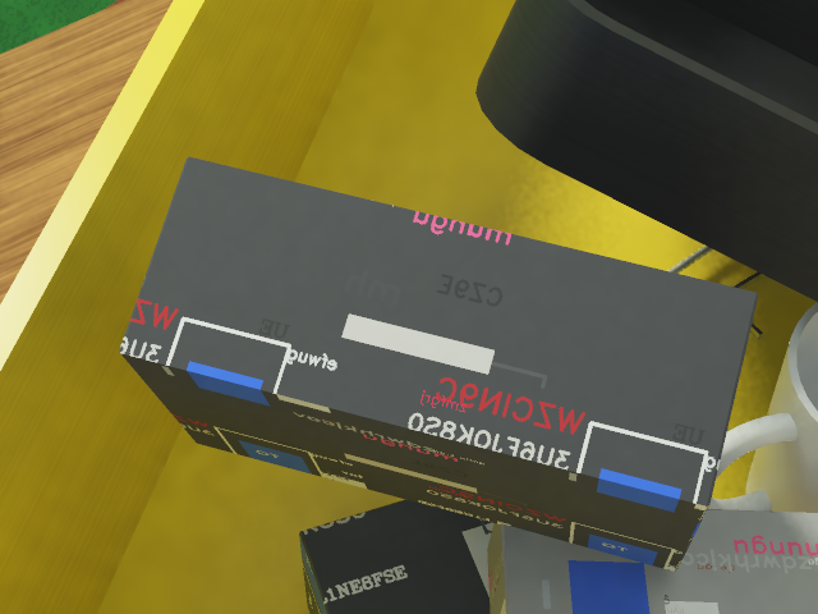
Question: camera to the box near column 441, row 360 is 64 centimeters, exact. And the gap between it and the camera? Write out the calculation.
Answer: Distance from the camera ≈ 64.0 cm, as given
There's nothing to calculate: the depth is 64.0 cm.
